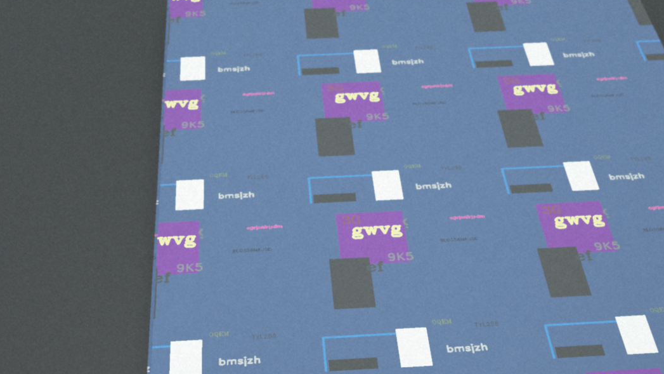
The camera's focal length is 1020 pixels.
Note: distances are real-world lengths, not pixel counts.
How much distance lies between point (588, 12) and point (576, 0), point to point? 0.7 centimeters
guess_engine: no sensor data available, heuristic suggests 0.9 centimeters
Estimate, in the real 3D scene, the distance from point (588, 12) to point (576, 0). 0.7 centimeters
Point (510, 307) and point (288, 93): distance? 10.1 centimeters
